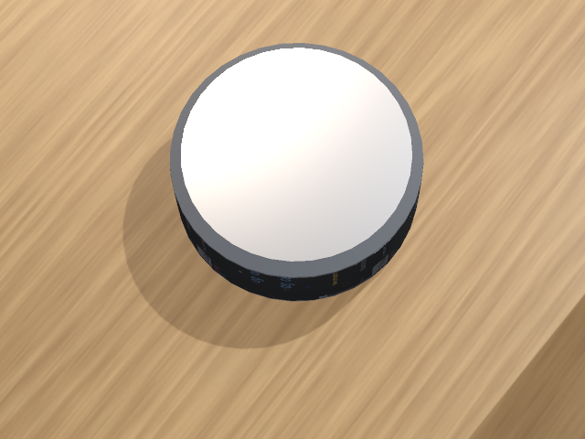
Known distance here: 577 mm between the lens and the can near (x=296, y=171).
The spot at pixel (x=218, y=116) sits 586 mm from the camera.
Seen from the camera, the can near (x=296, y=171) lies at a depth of 577 mm.
